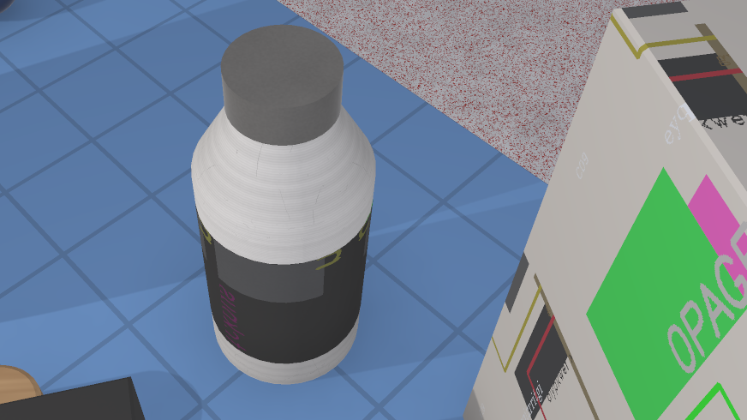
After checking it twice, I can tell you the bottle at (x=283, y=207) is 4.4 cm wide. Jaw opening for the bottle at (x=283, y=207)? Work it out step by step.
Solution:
Actual size = 4.4 cm (from the question)
There's nothing to calculate: the width is 4.4 cm.
